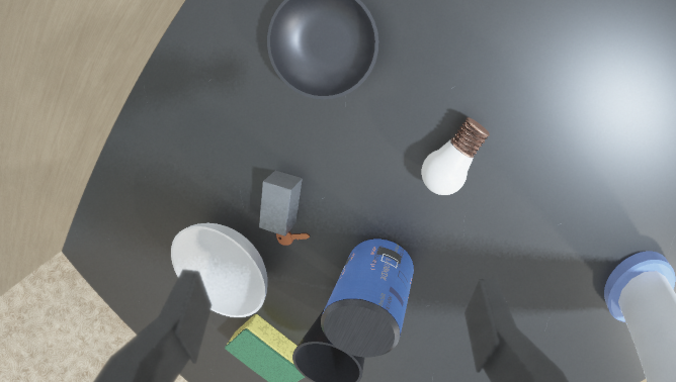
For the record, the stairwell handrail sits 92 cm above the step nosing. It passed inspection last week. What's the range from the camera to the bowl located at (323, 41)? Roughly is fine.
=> about 34 cm
